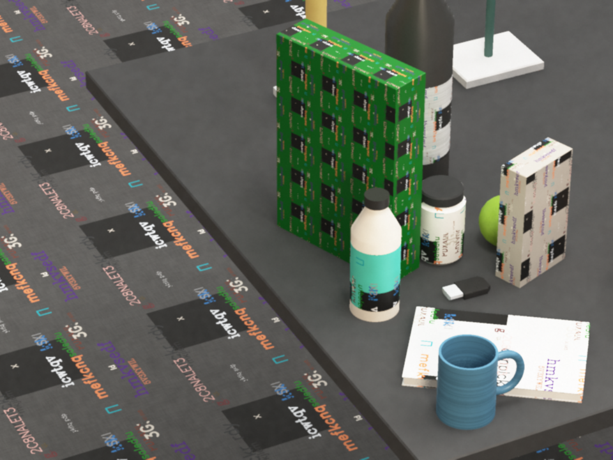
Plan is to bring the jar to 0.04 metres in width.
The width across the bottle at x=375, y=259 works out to 0.06 metres.
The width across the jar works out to 0.05 metres.
